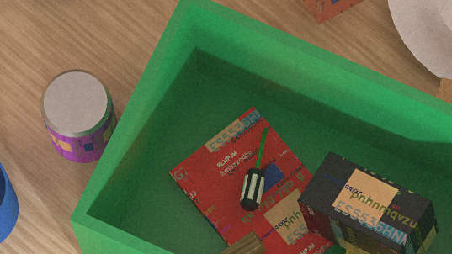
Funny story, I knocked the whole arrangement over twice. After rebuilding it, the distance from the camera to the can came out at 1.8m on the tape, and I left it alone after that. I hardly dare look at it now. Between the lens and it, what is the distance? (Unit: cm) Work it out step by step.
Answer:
Distance = 180.0 cm (as stated)
Answer: 180.0 cm
